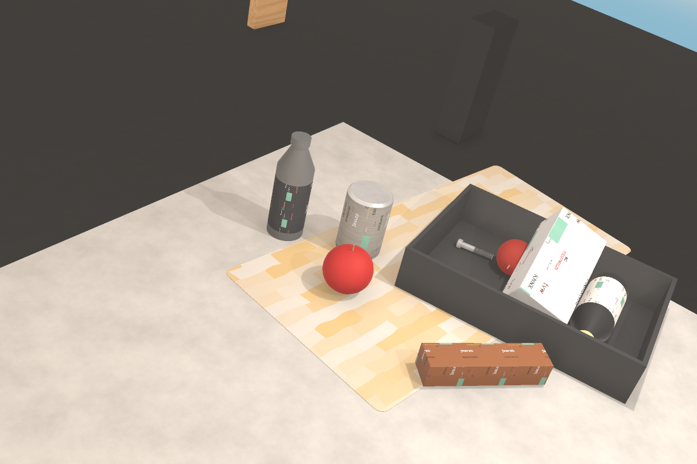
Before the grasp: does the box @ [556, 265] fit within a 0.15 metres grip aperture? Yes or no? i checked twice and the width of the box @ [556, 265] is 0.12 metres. yes
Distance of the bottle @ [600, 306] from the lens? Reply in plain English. Seen from the camera, the bottle @ [600, 306] lies at a depth of 1.36 metres.
